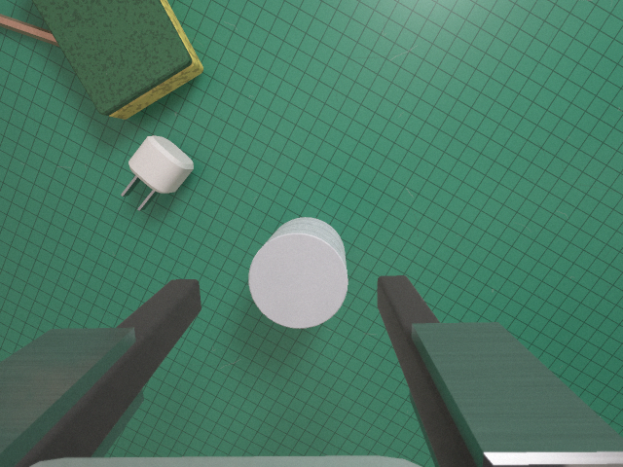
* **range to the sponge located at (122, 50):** 0.19 m.
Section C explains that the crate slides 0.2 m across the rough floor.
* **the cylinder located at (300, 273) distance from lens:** 0.18 m.
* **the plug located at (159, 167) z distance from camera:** 0.2 m.
